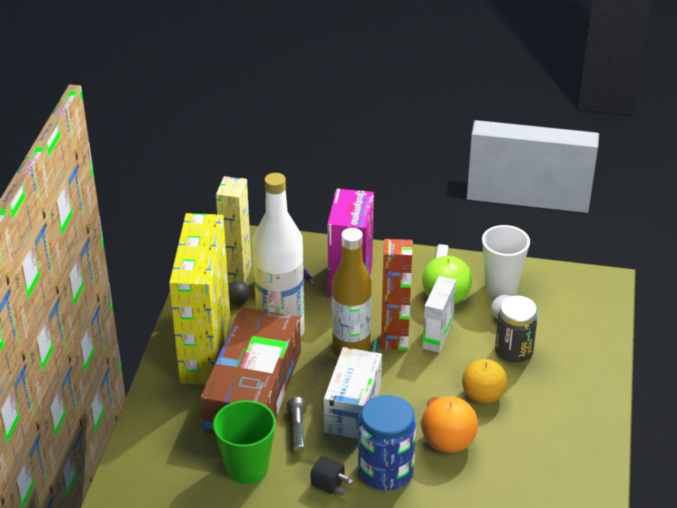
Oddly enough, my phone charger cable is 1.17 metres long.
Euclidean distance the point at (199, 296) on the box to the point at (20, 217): 0.32 metres
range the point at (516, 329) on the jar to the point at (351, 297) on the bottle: 0.26 metres
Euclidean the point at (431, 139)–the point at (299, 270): 1.85 metres
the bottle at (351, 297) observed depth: 2.07 metres
